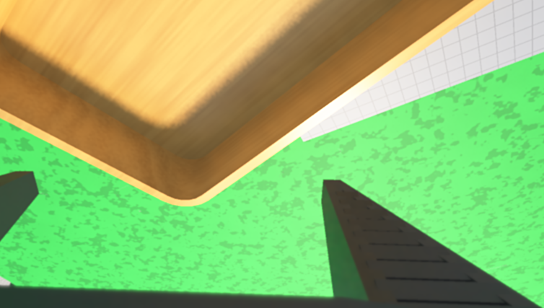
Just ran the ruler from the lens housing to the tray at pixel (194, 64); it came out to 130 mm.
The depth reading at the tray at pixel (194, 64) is 130 mm.
